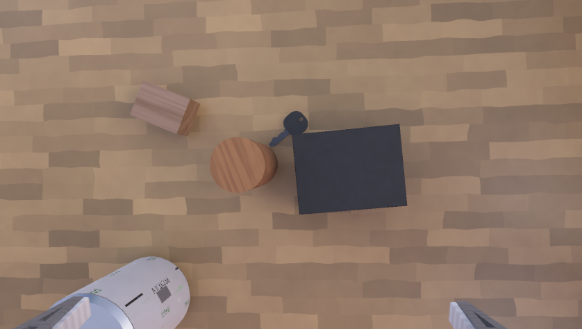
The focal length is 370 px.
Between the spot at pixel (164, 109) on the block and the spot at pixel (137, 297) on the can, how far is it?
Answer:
15.7 centimeters
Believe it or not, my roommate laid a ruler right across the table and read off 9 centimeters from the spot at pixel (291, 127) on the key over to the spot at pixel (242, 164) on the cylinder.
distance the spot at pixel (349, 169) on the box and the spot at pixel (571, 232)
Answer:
21.1 centimeters
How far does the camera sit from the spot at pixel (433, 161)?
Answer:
33.7 centimeters
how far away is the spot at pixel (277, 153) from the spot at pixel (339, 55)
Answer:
10.7 centimeters
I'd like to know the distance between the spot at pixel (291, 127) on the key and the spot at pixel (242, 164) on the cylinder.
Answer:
9 centimeters
